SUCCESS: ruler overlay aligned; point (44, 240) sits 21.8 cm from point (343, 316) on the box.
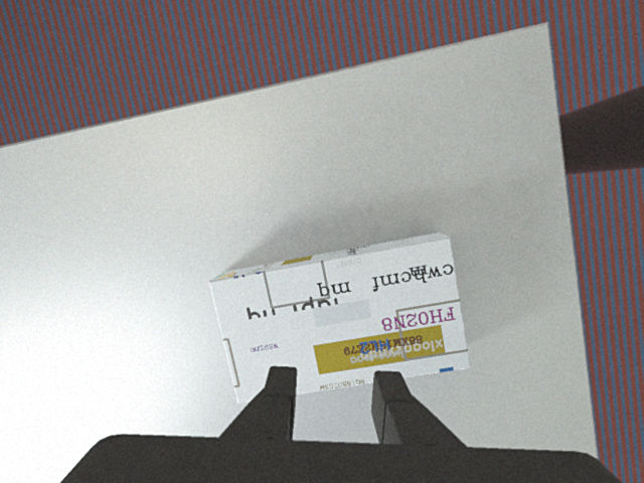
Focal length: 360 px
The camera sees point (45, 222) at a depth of 25.6 cm.
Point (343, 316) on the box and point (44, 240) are 21.8 cm apart.
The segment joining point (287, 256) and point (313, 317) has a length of 4.8 cm.
